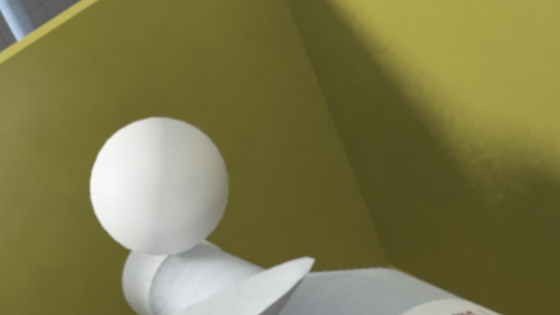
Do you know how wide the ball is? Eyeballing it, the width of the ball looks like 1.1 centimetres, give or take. 3.8 centimetres.
